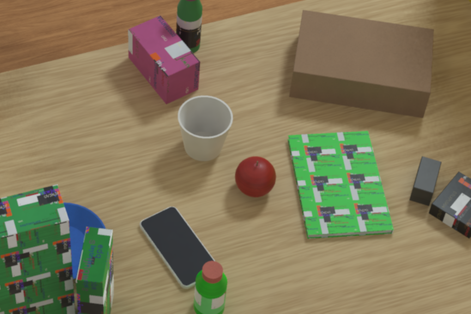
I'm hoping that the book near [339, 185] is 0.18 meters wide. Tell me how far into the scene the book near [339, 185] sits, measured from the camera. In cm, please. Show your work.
Real span: about 14.0 cm
Edges: (298, 193), (379, 176)
Span in the image = sqrt((379 - 298)^2 + (193 - 176)^2) = 83 px
Focal length: about 1160 px
Depth = focal length * real span / span in the image = 1160 * 14.0 / 83 = 195.7 cm
